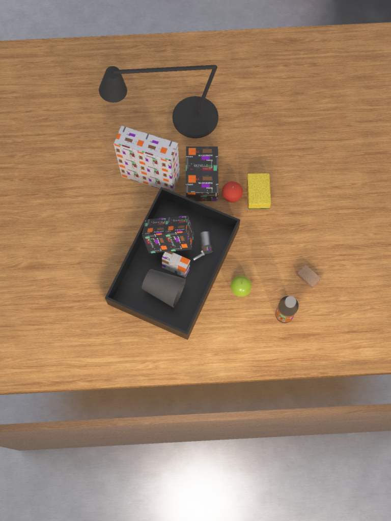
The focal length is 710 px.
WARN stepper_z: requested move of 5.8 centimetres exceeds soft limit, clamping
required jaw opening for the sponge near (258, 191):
7 centimetres
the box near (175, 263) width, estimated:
9 centimetres
